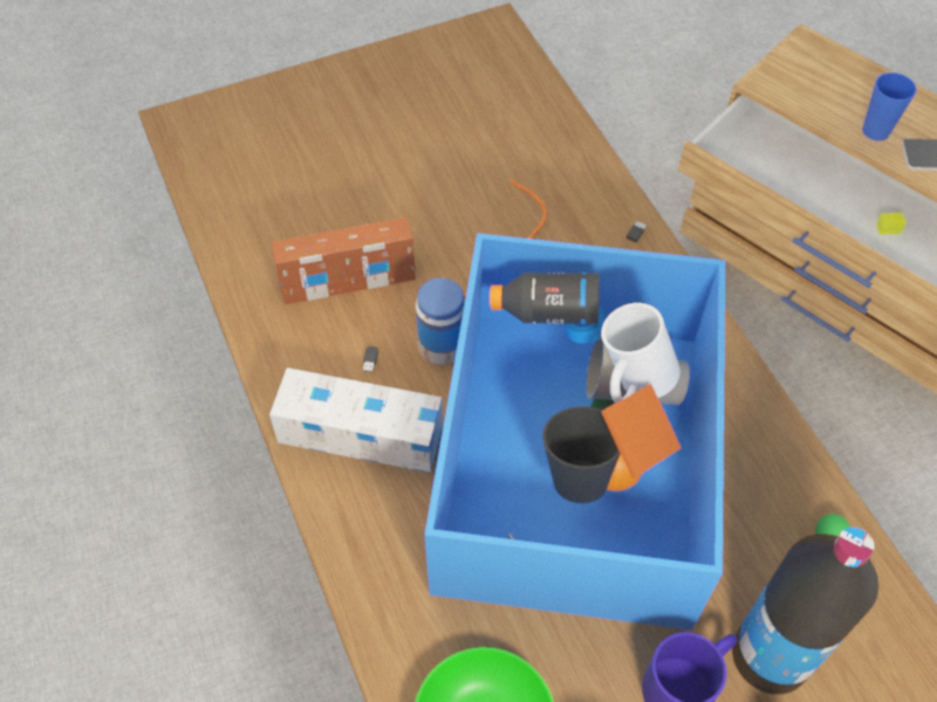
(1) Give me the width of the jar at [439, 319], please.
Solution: 55 millimetres
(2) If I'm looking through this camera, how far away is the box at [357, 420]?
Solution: 1279 millimetres
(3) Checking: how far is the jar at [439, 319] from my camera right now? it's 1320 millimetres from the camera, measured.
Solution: 1320 millimetres
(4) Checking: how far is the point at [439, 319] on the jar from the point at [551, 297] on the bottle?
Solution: 147 millimetres
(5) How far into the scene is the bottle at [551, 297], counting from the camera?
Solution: 1261 millimetres
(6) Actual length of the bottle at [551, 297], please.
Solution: 129 millimetres
